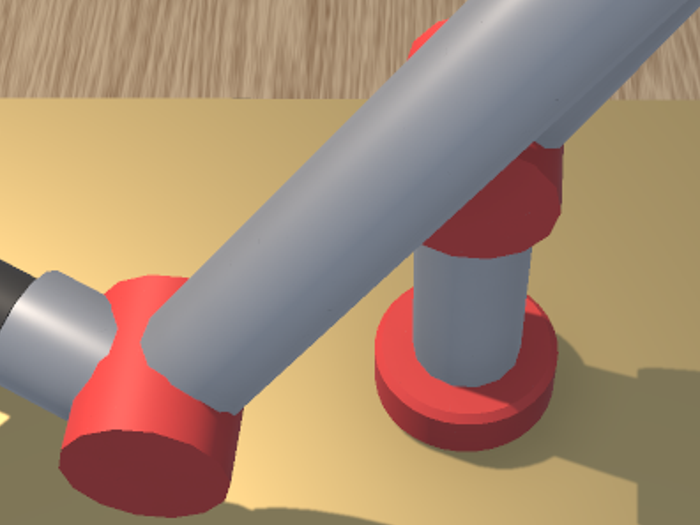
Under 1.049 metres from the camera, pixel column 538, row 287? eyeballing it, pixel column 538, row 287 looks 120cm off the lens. yep
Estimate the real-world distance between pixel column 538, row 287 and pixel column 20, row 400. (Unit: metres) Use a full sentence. The straight-line distance between pixel column 538, row 287 and pixel column 20, row 400 is 0.296 metres.
